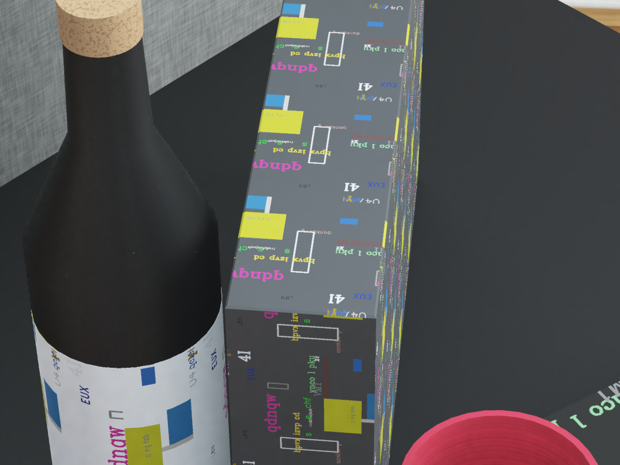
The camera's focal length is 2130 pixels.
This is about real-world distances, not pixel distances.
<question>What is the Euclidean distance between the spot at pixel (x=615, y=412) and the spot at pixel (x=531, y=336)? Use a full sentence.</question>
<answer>The 3D distance between the spot at pixel (x=615, y=412) and the spot at pixel (x=531, y=336) comes to 9.1 cm.</answer>
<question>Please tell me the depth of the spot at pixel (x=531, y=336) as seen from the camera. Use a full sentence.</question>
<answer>The camera is separated from the spot at pixel (x=531, y=336) by 104.4 cm.</answer>
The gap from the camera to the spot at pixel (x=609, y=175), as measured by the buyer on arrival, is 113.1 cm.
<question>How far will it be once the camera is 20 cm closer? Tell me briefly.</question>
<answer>That comes to 93.1 cm.</answer>
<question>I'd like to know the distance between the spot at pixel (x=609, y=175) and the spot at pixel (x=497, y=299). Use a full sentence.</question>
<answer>Taking depth into account, the spot at pixel (x=609, y=175) and the spot at pixel (x=497, y=299) are 11.3 cm apart.</answer>
